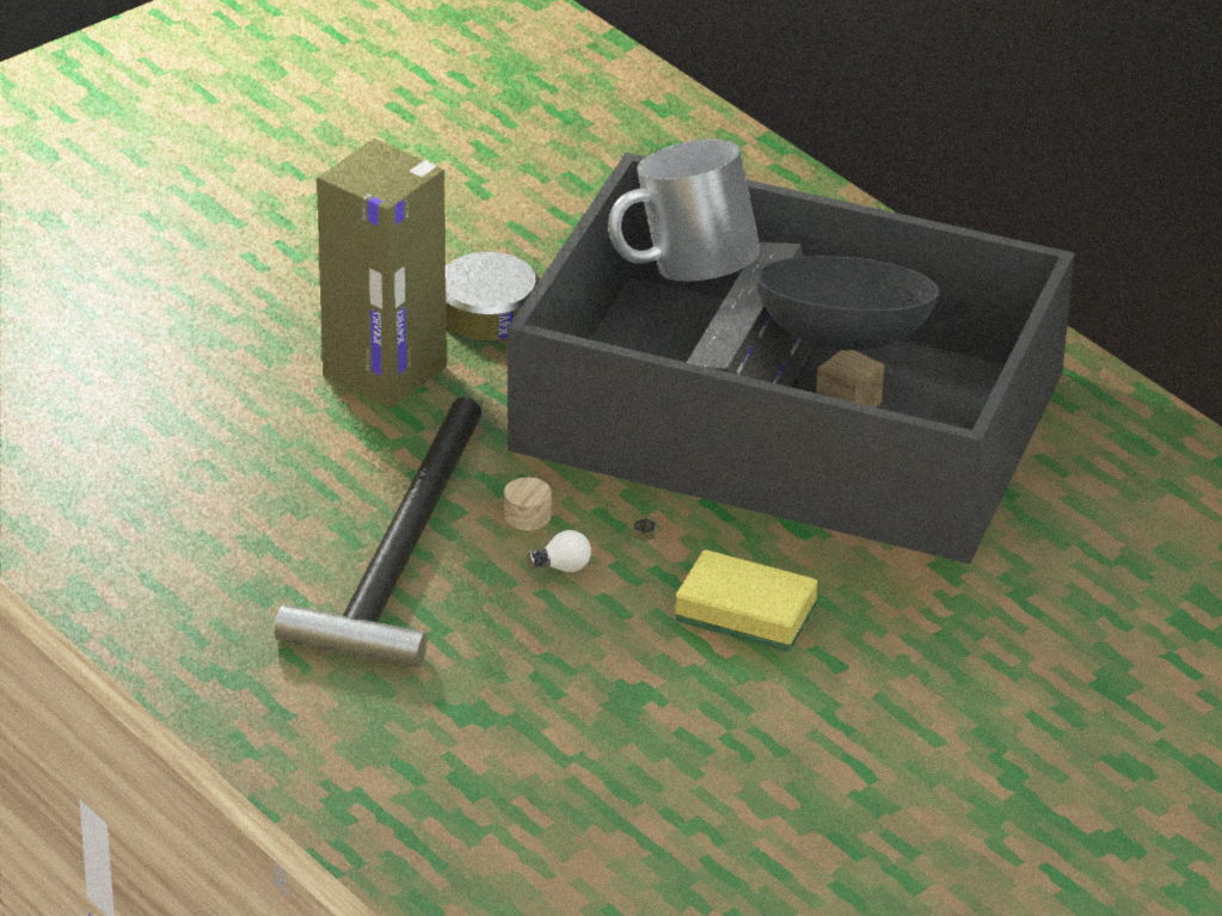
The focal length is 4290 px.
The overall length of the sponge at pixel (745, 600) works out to 0.1 m.
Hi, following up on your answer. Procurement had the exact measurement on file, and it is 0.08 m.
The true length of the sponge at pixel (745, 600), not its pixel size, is 0.08 m.
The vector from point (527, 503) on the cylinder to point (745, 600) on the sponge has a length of 0.17 m.
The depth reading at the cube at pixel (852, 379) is 2.79 m.
